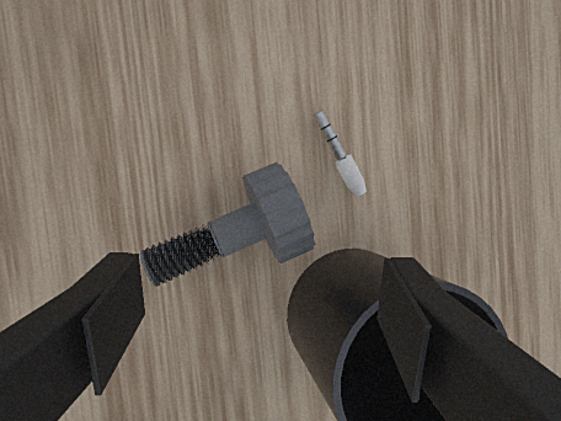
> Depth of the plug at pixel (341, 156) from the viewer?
0.215m
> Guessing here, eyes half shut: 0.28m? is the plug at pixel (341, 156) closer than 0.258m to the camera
yes
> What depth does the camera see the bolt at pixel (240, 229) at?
0.18m
